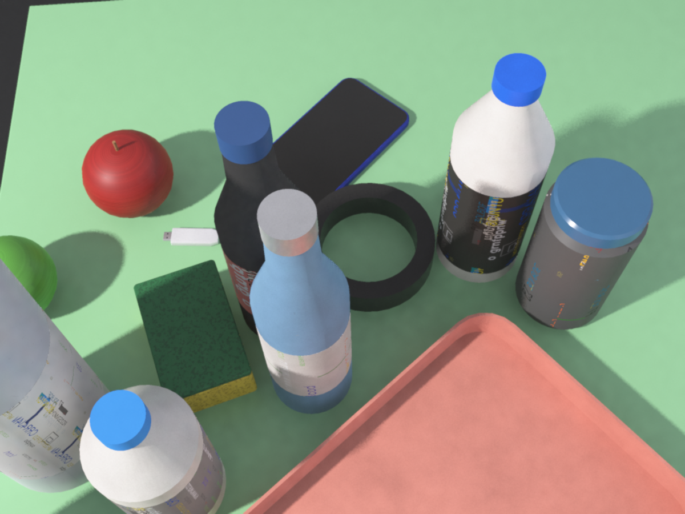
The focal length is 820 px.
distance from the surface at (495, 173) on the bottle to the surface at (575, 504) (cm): 23.5
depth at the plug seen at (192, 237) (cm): 66.4
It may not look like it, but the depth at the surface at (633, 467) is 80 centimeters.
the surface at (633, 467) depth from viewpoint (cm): 80
